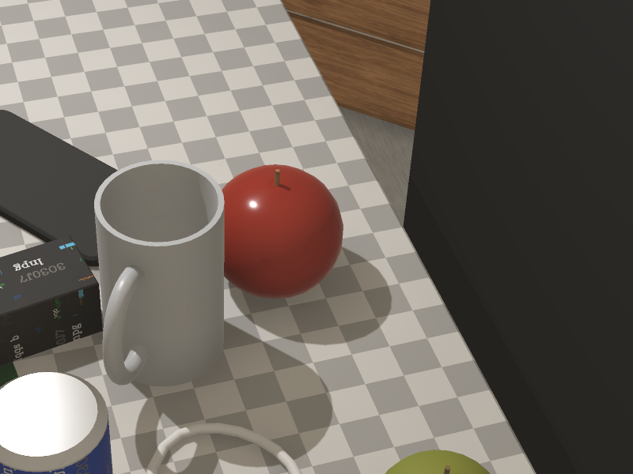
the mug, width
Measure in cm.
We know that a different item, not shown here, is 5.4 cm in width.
about 6.4 cm
